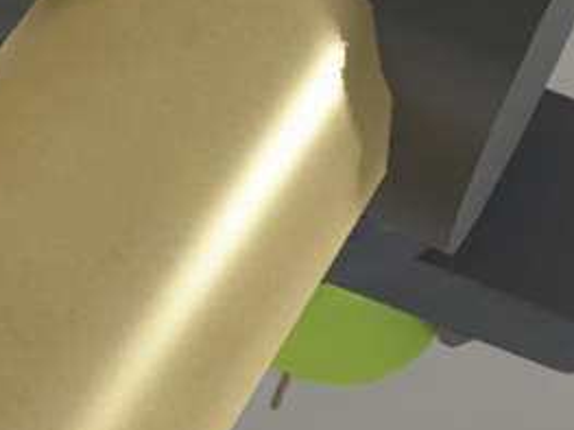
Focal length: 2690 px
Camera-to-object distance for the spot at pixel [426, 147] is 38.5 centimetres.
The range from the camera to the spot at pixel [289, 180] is 36.3 centimetres.
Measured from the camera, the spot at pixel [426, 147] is 38.5 centimetres away.
